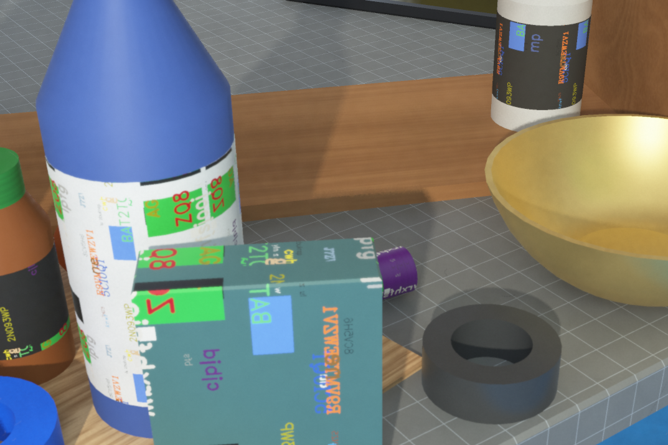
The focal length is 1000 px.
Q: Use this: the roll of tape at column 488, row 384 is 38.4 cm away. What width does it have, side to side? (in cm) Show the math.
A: Distance = 38.4 cm (your figure)
Edges: (422, 361), (559, 367)
Span in the image = sqrt((559 - 422)**2 + (367 - 361)**2) = 137 px
True span = distance * span in the image / focal length = 38.4 * 137 / 1000 = 5.3 cm
